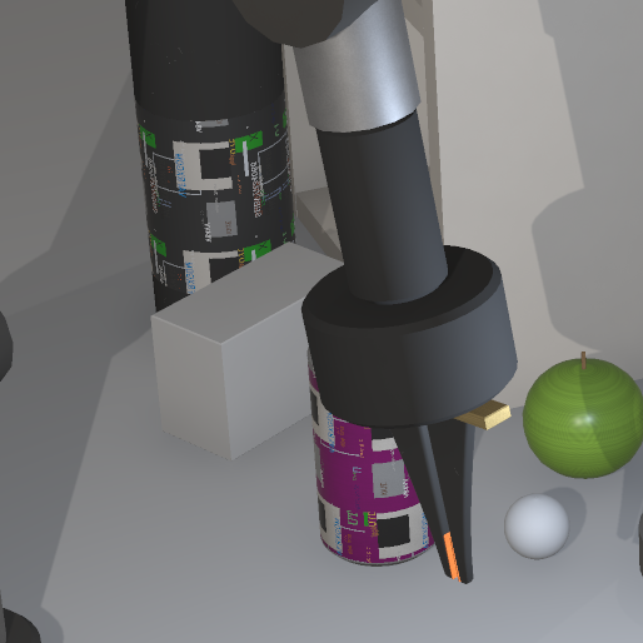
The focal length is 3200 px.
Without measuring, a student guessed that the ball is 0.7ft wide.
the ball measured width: 0.1ft.
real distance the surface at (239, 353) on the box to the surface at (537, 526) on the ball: 0.7ft.
